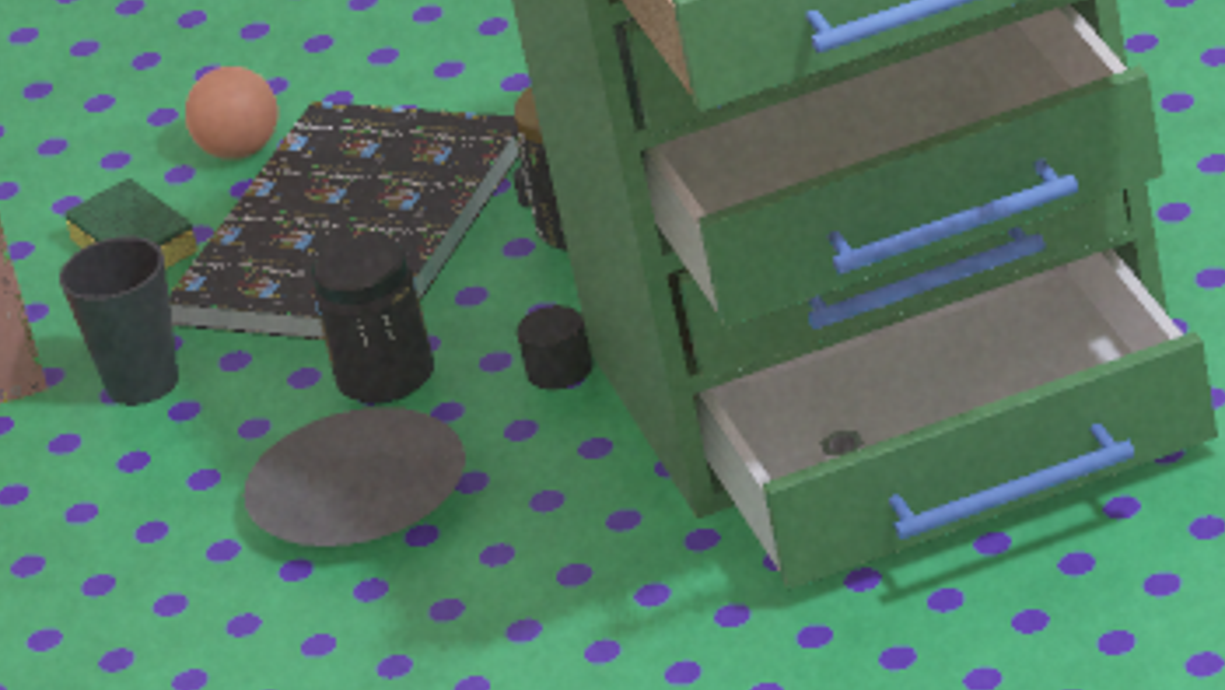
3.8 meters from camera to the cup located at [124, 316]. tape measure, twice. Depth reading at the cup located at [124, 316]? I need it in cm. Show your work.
Depth = 380.0 cm (given)
There's nothing to calculate: the depth is 380.0 cm.
